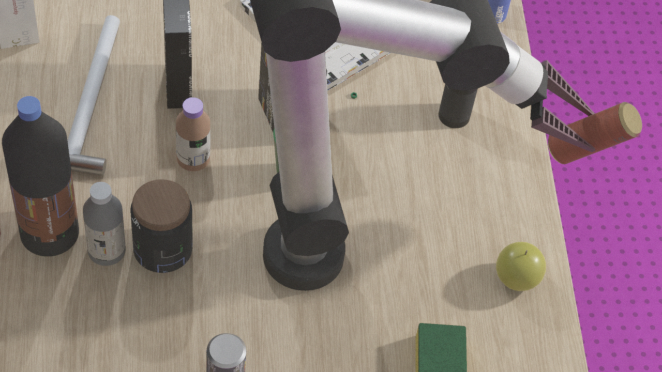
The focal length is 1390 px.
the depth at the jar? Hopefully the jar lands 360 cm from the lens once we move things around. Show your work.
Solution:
True size ~ 8.6 cm
Edge pixels: (131, 226), (192, 225)
Size in the image = sqrt((192 - 131)**2 + (226 - 225)**2) = 61 px
Depth = focal length * true size / size in the image = 1390 * 8.6 / 61 = 196.0 cm
